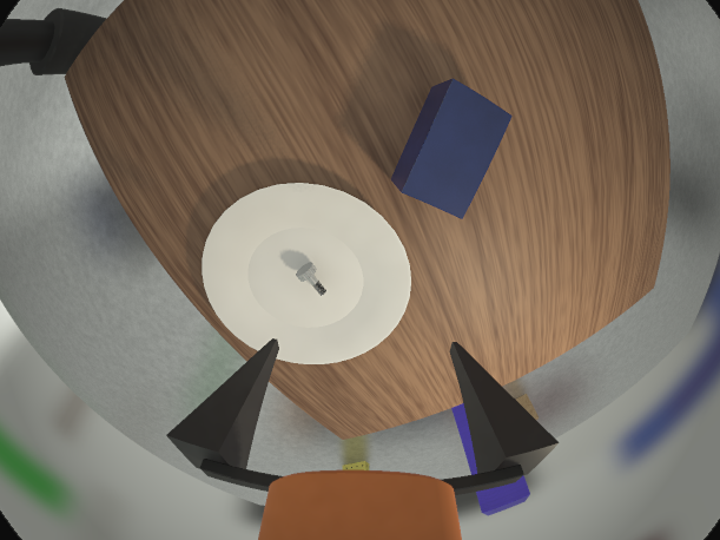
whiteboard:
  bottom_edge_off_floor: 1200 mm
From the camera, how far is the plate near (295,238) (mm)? Approximately 238 mm
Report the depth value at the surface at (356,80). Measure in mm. Approximately 177 mm
